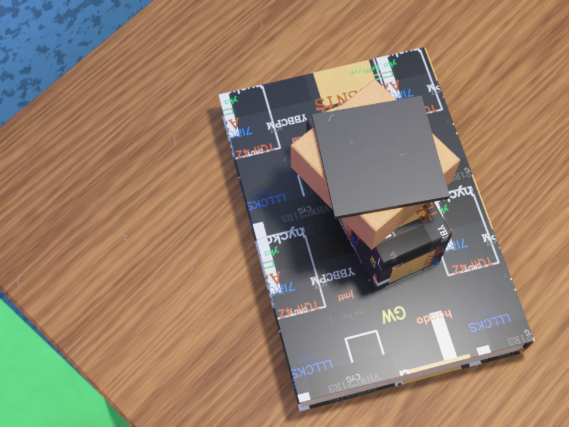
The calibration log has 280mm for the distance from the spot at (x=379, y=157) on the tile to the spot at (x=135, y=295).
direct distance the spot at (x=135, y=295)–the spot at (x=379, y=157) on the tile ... 280mm
